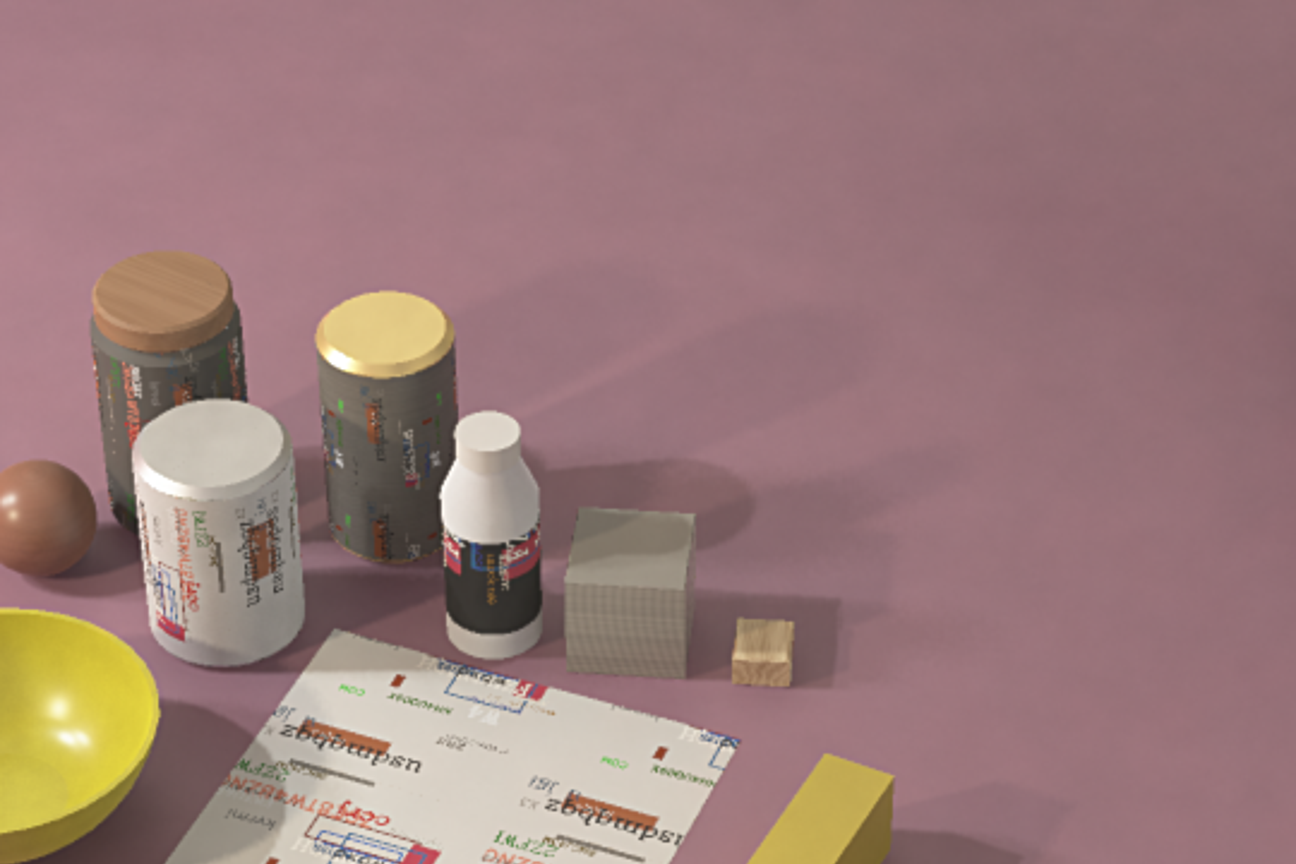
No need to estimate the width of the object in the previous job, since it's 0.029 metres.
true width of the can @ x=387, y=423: 0.06 metres
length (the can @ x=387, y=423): 0.13 metres
